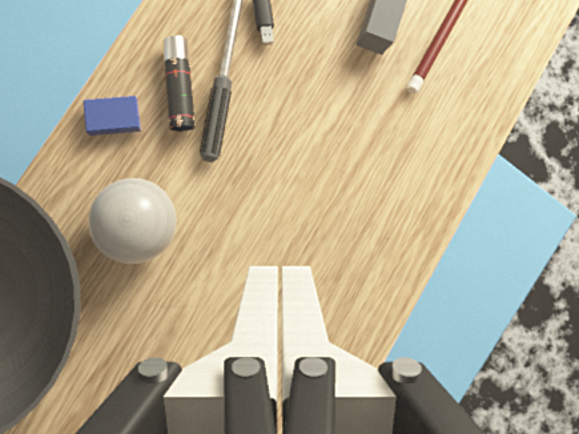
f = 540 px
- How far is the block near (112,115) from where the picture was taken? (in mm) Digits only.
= 372
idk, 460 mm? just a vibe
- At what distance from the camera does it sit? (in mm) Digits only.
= 372
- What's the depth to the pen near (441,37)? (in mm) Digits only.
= 421
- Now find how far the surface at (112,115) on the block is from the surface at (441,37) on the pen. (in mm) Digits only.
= 256
